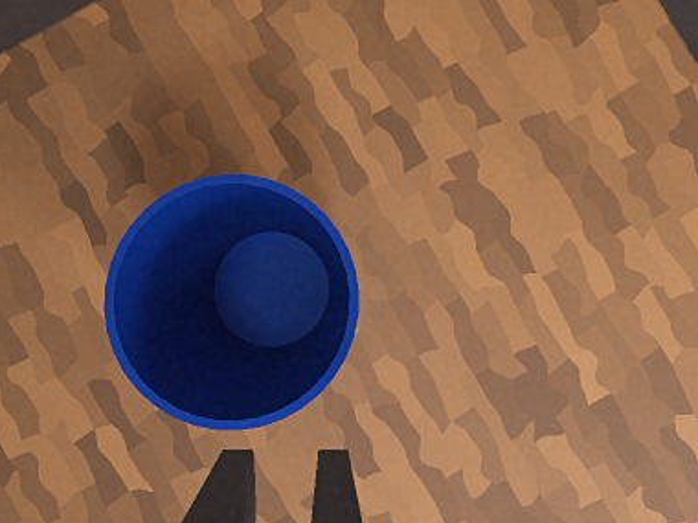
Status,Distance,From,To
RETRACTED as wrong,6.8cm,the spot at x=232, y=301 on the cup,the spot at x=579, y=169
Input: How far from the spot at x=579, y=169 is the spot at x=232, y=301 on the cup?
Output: about 16.4cm
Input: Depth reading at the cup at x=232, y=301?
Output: about 38.5cm
